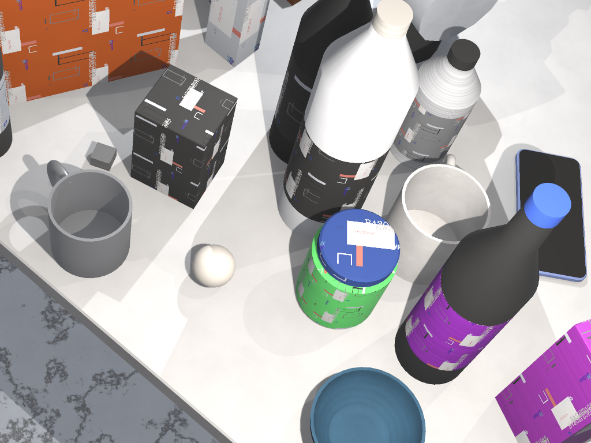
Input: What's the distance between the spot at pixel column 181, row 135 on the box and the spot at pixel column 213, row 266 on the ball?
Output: about 130 mm
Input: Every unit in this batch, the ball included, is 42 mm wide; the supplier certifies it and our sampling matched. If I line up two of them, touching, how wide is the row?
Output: 84 mm
